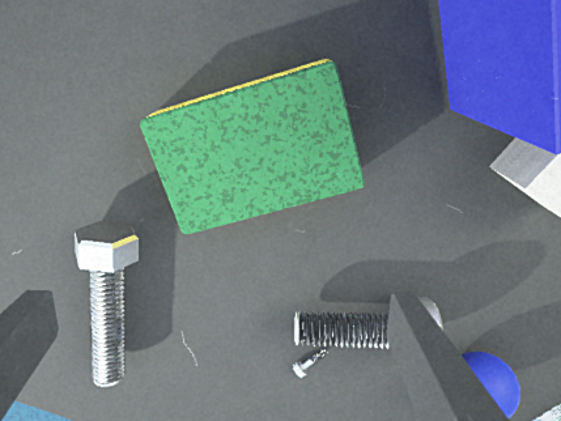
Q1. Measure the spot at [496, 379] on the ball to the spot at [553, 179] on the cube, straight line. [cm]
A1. ~11.9 cm

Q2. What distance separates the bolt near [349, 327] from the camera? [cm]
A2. Estimated at 25.8 cm.

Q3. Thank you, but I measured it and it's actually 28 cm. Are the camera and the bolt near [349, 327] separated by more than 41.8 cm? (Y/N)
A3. N.

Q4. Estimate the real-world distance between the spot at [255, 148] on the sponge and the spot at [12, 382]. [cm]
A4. It comes to 15.9 cm.

